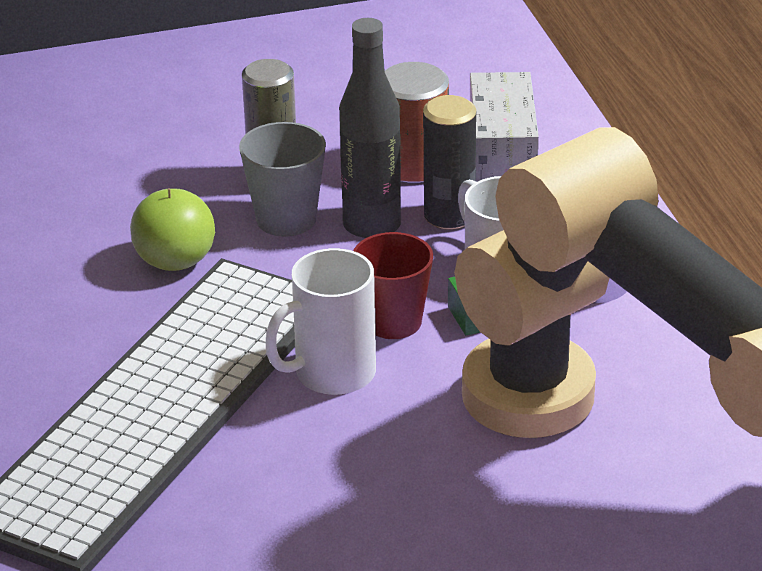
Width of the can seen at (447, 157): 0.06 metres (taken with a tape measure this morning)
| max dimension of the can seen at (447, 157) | 0.16 metres |
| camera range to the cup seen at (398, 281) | 2.39 metres |
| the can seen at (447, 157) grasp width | 0.06 metres |
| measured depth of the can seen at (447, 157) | 2.56 metres |
